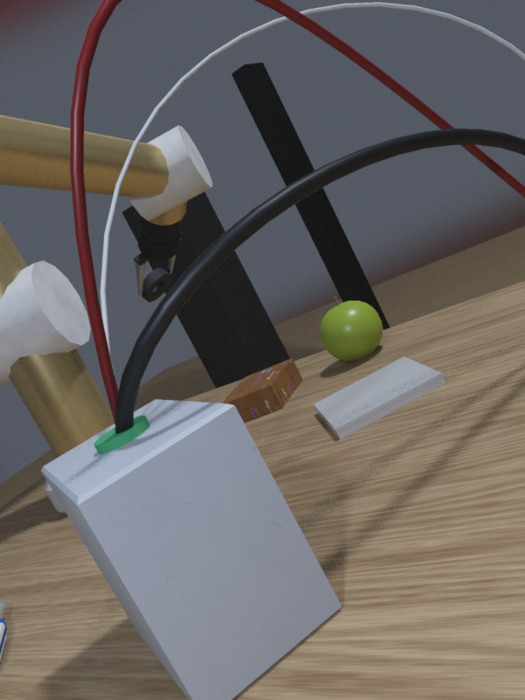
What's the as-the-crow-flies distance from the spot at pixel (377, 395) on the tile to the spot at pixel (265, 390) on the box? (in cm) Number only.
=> 16.8
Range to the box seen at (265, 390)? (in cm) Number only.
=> 69.3
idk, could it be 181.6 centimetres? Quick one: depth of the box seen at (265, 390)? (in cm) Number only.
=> 69.3
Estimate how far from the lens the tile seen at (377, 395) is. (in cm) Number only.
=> 55.2
